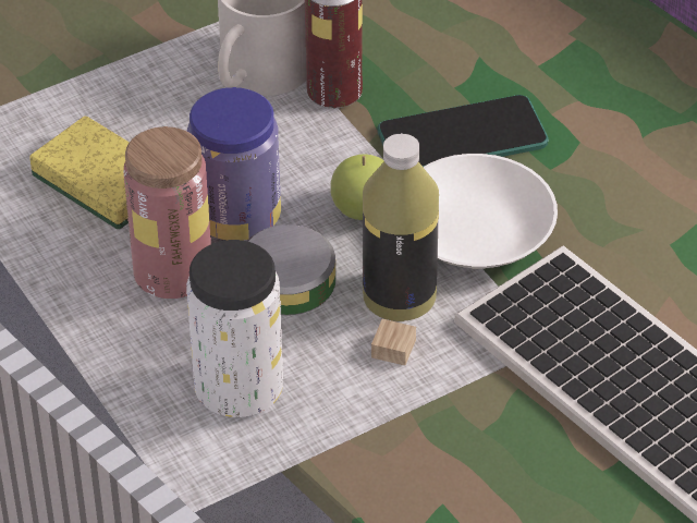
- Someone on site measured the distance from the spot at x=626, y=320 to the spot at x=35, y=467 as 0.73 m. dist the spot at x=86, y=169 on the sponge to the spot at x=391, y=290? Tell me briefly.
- Straight line: 0.33 m.
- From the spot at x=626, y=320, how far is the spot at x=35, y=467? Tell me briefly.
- It's 0.73 m, as stated.
